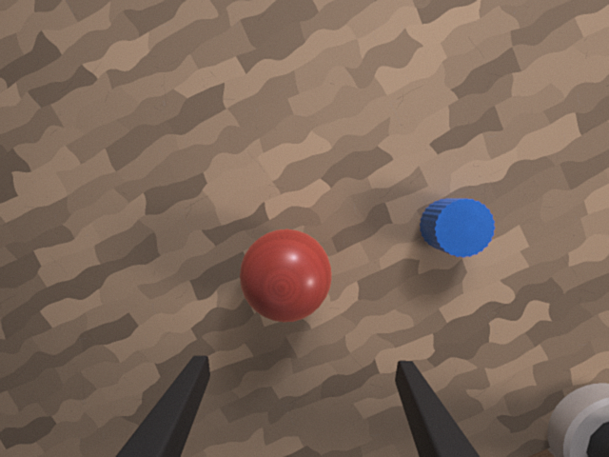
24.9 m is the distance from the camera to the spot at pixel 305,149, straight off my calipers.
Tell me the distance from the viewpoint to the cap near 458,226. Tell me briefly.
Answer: 22 cm or so.
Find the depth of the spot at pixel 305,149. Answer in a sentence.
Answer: I think there's been a mix-up: it looks like 24.9 cm, not 24.9 m.
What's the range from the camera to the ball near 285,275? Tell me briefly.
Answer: About 19.1 cm from the camera.
